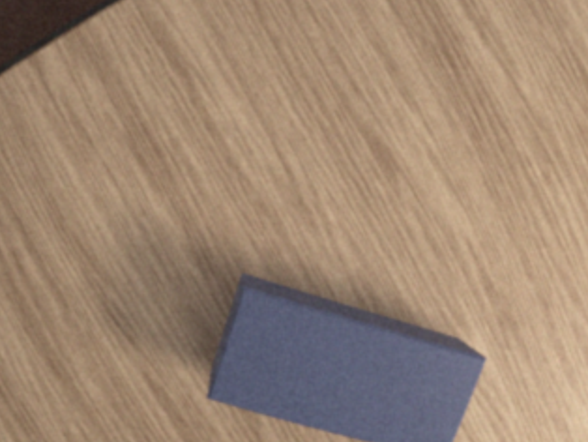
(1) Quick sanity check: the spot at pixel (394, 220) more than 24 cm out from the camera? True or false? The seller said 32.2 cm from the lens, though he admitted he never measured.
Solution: True
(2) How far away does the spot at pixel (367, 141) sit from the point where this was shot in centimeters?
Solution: 28.4 cm
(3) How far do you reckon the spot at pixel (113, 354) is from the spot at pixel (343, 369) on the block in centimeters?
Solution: 11.3 cm
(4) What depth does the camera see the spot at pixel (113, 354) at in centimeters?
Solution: 27.9 cm
